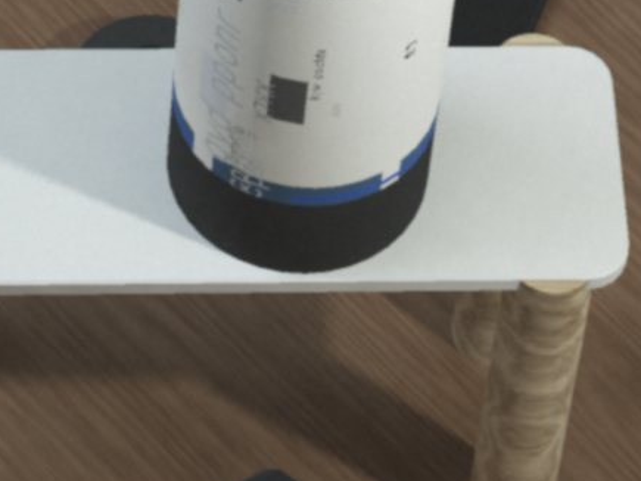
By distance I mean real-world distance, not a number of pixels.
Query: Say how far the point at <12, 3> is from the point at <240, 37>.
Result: 0.36 m
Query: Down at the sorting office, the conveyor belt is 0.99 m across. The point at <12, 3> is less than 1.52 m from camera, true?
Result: No.
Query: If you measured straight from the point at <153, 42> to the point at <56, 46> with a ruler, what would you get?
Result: That's roughly 0.04 m.
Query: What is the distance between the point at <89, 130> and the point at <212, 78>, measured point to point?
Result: About 0.1 m.
